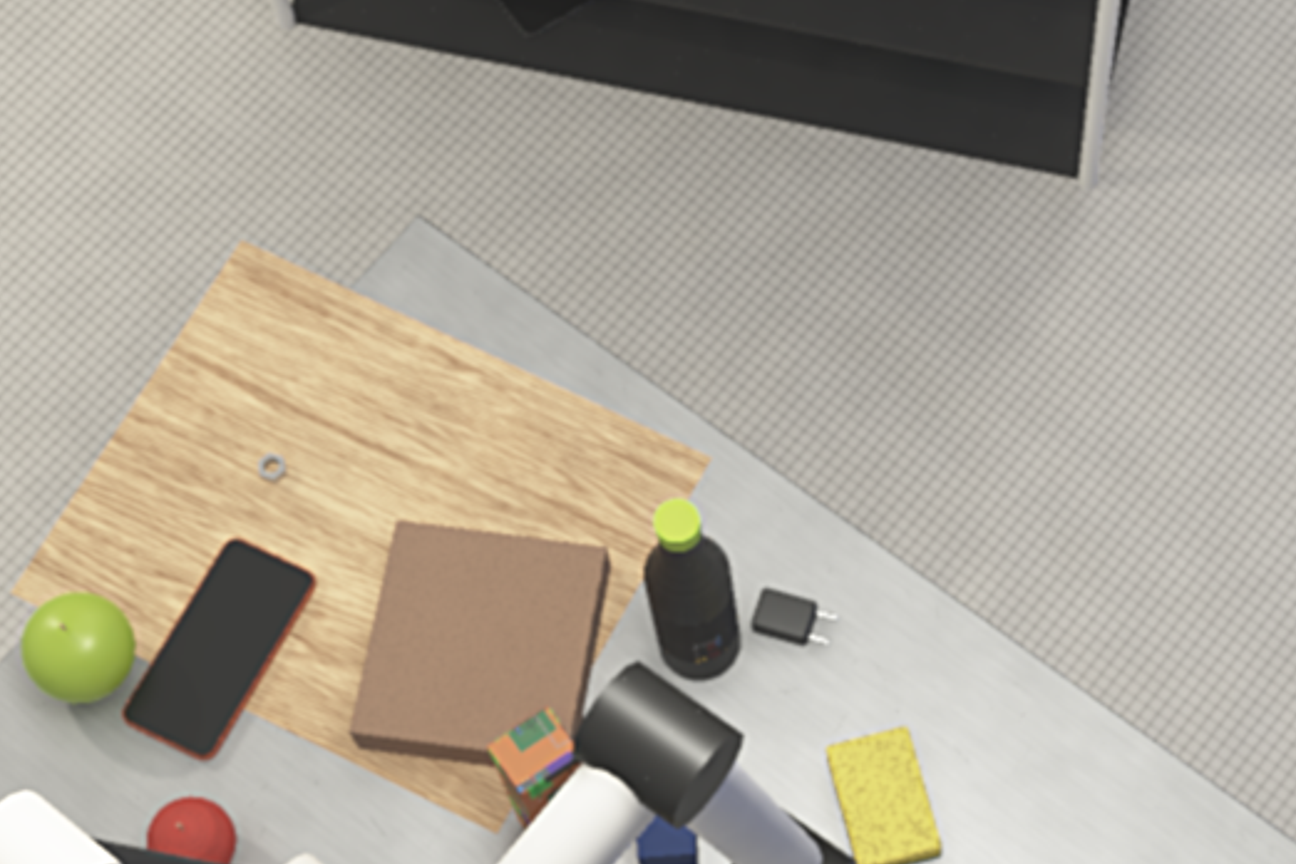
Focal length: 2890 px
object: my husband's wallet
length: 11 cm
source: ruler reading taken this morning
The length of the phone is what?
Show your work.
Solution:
Depth ≈ 209.1 cm
Endpoints: (164, 741), (276, 554)
Size in pixels = √((276 − 164)² + (741 − 554)²) = 218 px
Actual size = depth × size in pixels ÷ focal length = 209.1 × 218 ÷ 2890 = 15.8 cm
